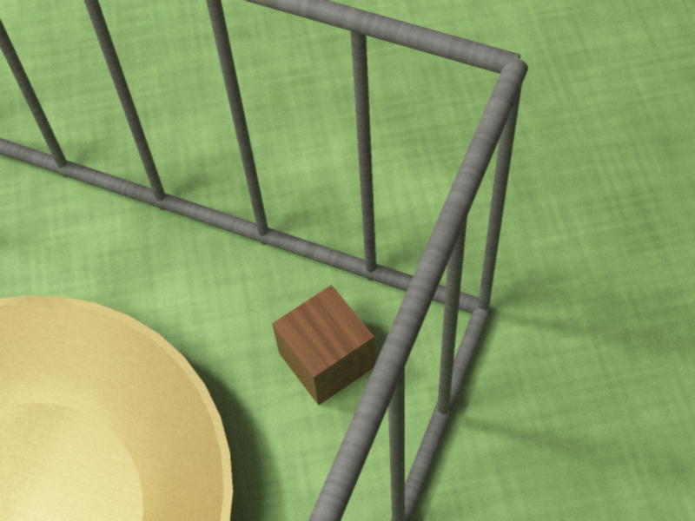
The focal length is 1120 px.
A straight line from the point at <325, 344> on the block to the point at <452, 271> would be 10 centimeters long.
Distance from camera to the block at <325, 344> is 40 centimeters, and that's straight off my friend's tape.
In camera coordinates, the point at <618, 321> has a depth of 43 centimeters.
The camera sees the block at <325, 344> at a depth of 40 centimeters.
